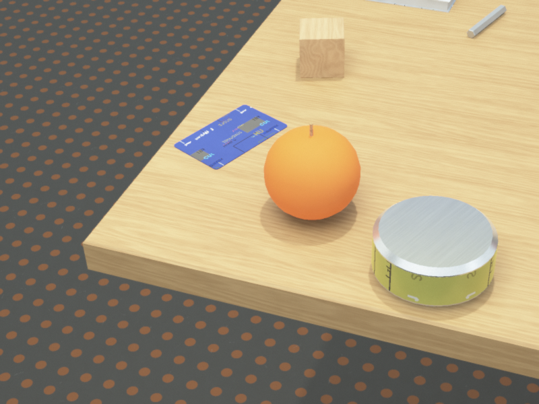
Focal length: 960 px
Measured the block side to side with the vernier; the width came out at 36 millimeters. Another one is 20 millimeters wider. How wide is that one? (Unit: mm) 56 millimeters
